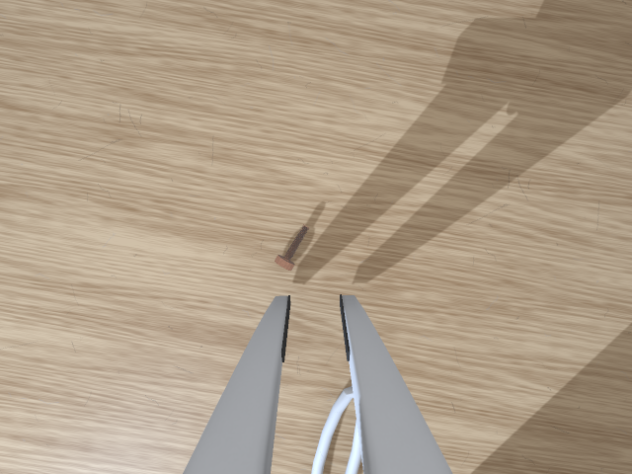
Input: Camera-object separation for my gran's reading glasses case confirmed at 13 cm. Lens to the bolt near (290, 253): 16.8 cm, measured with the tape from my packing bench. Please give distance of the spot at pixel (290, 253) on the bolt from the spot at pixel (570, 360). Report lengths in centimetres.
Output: 20.3 cm
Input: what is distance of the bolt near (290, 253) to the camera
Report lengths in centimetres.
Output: The stated value is 16.8 cm.
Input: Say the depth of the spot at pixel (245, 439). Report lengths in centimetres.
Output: The depth is 9 cm.
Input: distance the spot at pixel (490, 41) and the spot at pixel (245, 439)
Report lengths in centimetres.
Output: I get 25.5 cm.
